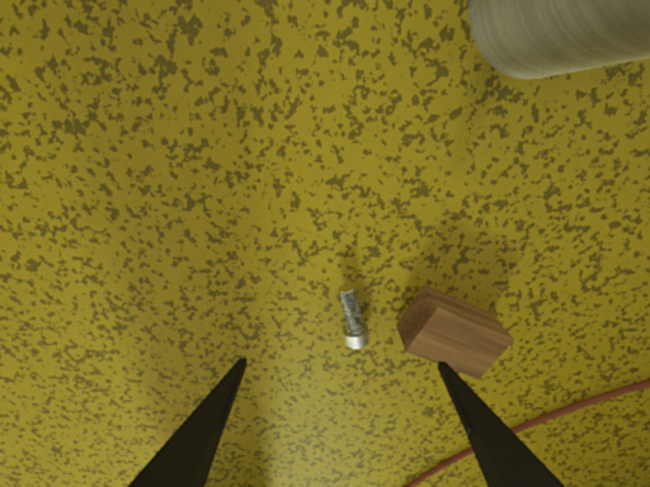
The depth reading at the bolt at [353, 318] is 17.2 centimeters.
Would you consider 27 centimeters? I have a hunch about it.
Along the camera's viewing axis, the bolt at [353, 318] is 17.2 centimeters out.
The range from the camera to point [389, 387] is 20.9 centimeters.
